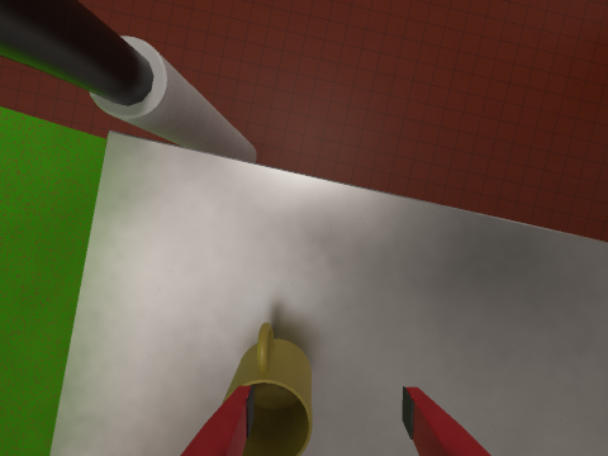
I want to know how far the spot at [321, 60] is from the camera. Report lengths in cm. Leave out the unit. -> 112.1
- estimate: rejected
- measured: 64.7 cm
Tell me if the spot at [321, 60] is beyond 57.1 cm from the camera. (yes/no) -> yes
